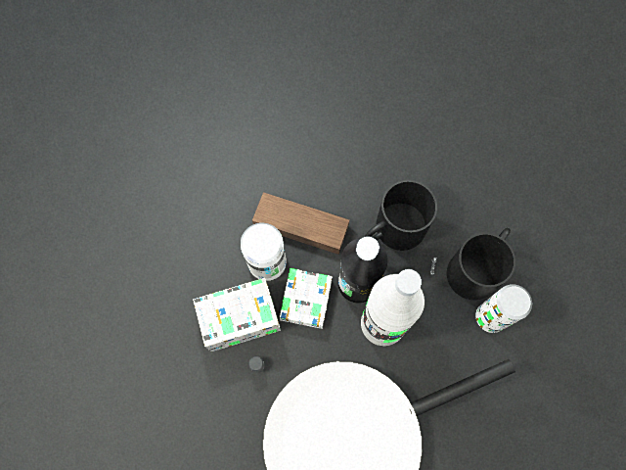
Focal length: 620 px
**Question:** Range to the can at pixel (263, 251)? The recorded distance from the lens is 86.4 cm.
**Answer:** 86.4 cm

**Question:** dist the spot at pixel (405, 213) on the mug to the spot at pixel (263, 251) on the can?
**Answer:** approximately 26 cm

